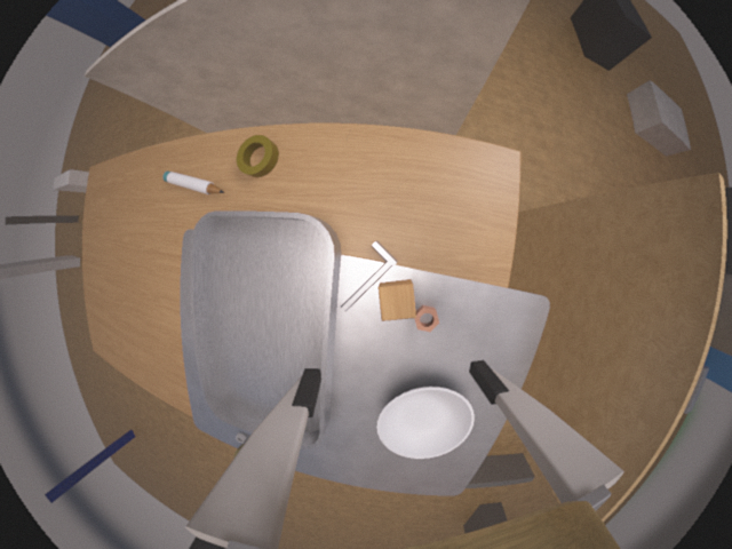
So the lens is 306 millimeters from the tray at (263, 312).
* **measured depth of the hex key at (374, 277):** 279 millimeters
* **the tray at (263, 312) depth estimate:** 306 millimeters
